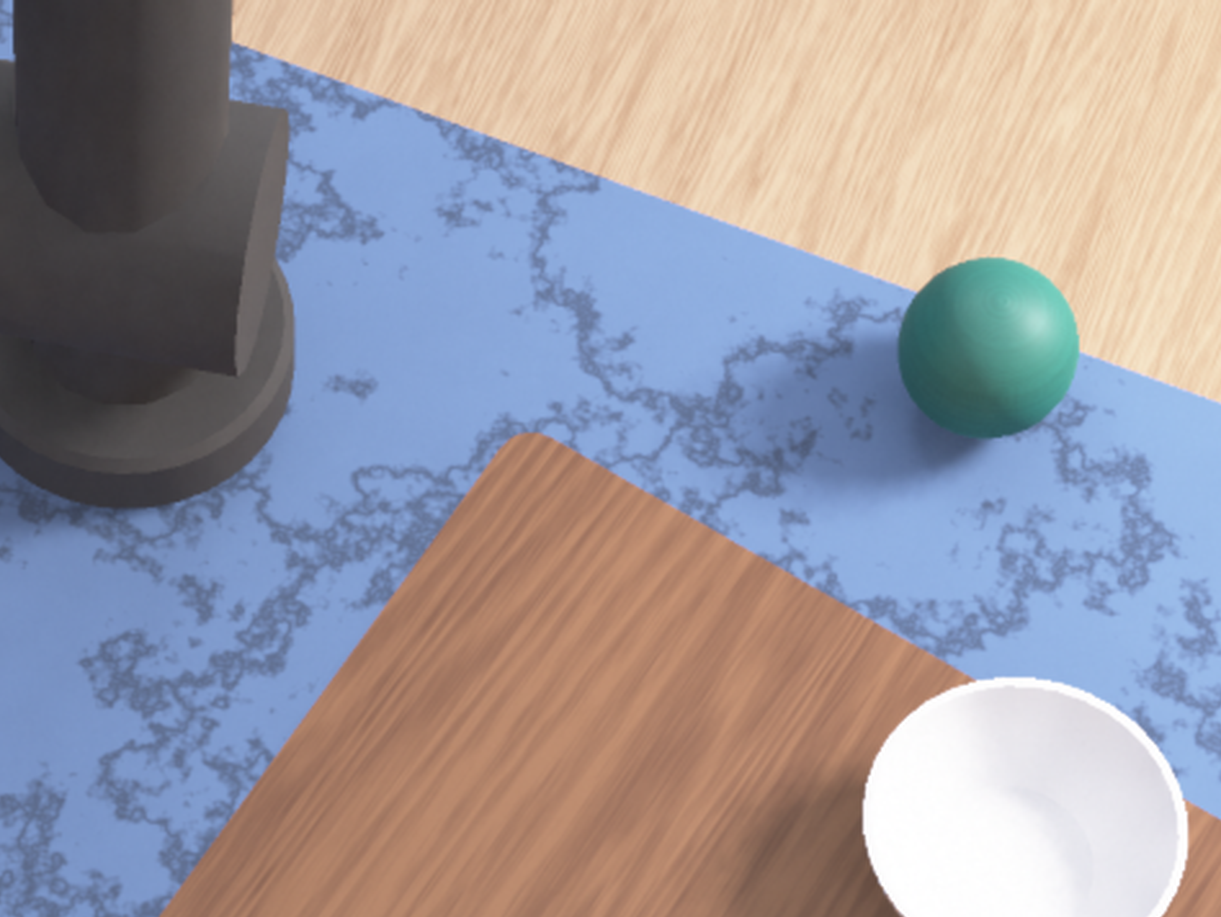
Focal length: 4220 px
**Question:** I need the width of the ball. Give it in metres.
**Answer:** 0.07

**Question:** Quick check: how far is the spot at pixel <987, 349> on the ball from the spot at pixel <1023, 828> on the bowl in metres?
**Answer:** 0.17

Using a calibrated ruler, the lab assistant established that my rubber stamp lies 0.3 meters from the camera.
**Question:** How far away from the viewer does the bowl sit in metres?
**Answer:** 1.52

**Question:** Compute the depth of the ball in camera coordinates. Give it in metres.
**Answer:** 1.53

